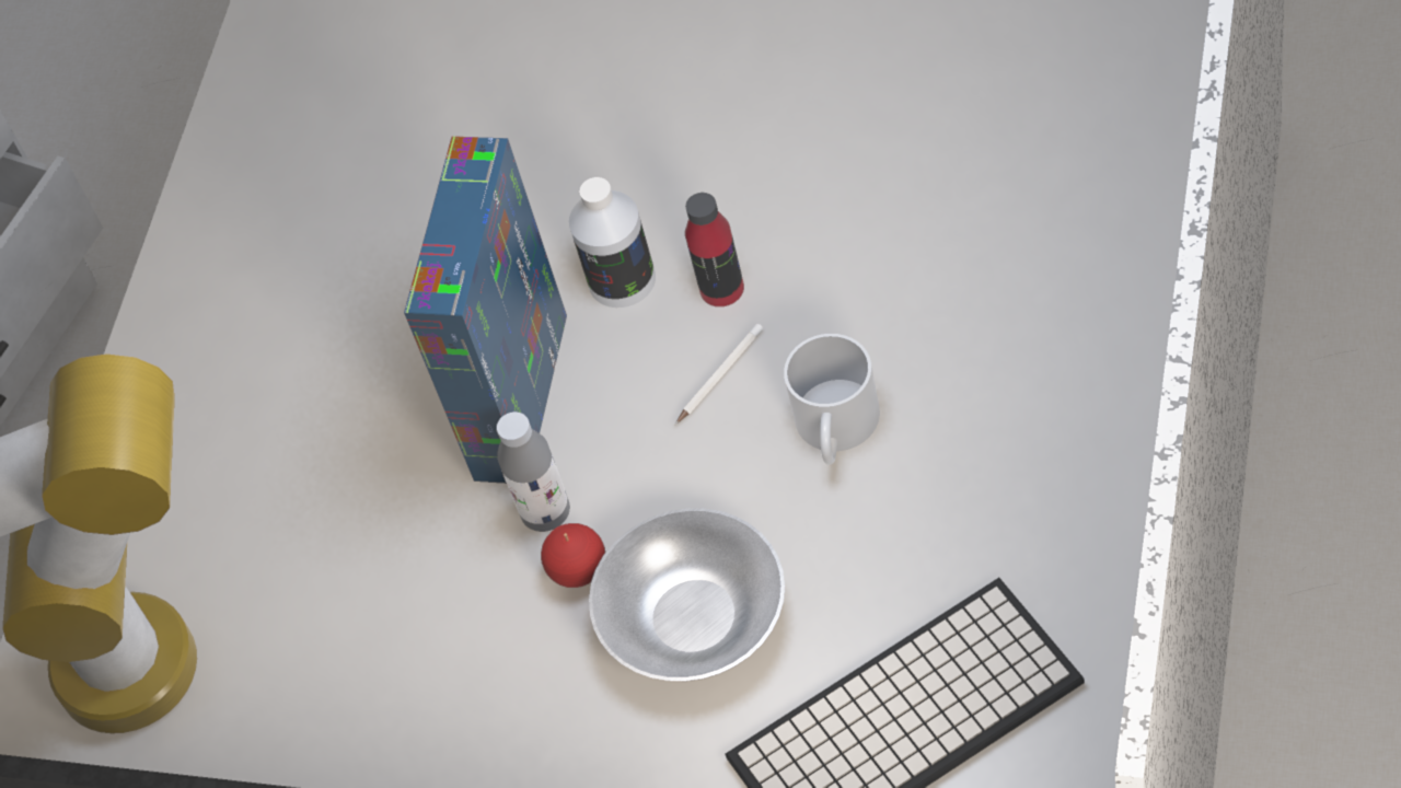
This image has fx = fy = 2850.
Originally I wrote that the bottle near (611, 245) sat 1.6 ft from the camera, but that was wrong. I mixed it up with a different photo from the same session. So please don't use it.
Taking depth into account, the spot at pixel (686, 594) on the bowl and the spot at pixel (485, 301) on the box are 1.1 ft apart.
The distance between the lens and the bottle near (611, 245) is 9.1 ft.
